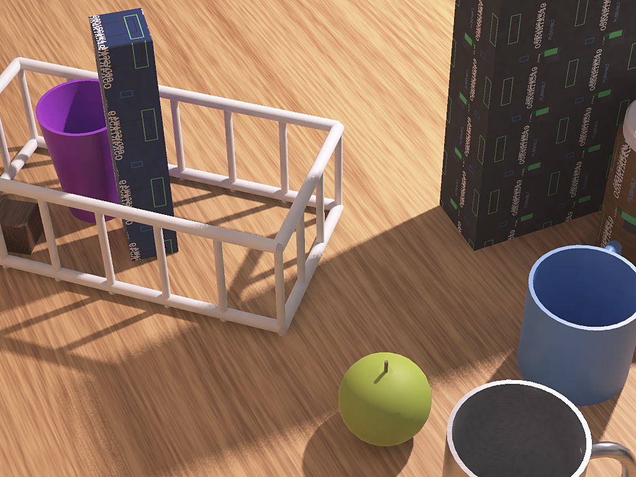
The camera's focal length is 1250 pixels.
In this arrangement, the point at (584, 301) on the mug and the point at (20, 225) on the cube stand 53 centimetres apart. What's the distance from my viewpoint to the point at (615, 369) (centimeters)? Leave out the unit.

105

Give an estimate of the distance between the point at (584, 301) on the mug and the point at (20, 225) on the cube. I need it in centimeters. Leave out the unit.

53

